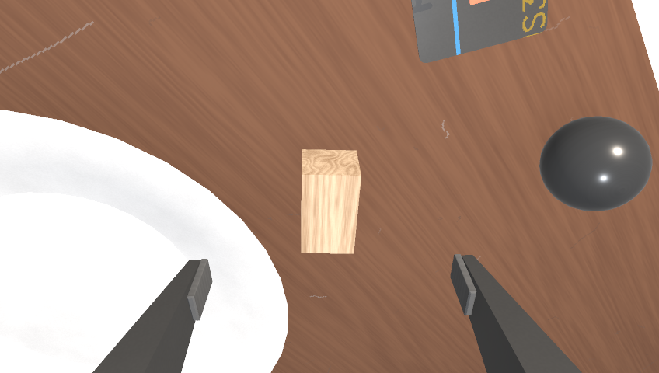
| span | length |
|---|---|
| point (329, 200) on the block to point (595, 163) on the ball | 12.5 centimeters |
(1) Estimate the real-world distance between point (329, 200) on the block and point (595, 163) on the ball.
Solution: 12.5 centimeters
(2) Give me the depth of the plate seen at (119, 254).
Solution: Approximately 25.7 centimeters
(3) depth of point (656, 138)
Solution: Approximately 23.2 centimeters
